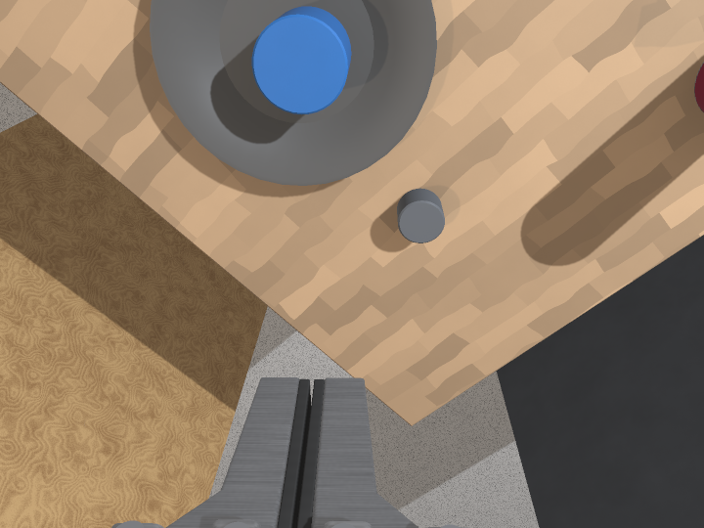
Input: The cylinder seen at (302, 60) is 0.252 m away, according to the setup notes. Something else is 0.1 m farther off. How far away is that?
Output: 0.352 m
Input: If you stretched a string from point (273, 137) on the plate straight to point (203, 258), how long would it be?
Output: 0.579 m
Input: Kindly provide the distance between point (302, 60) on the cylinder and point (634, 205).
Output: 0.198 m
